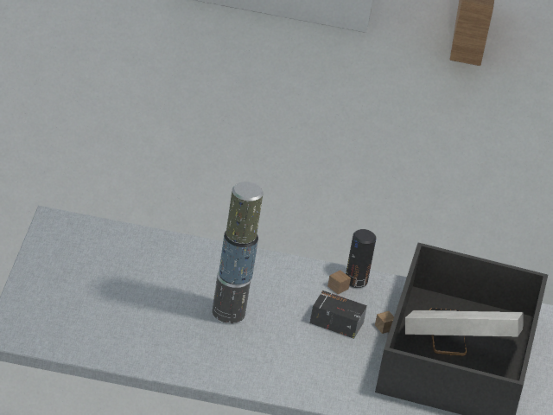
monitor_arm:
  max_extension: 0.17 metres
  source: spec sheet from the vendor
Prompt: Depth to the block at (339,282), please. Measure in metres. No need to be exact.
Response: Seen from the camera, the block at (339,282) lies at a depth of 4.7 metres.

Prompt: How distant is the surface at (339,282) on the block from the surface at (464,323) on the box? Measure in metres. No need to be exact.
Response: The vector from the surface at (464,323) on the box to the surface at (339,282) on the block has a length of 0.3 metres.

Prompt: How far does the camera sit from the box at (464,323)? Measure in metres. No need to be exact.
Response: Measured from the camera, the box at (464,323) is 4.5 metres away.

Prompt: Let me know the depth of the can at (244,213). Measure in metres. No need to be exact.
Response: Seen from the camera, the can at (244,213) lies at a depth of 4.4 metres.

